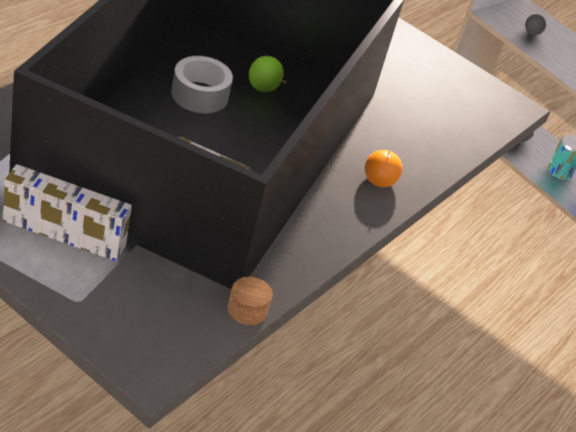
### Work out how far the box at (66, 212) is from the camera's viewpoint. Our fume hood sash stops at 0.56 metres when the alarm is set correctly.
About 1.64 metres.

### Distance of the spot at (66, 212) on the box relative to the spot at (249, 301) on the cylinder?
About 0.3 metres.

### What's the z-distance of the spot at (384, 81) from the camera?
About 2.16 metres.

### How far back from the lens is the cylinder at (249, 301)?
About 1.61 metres.

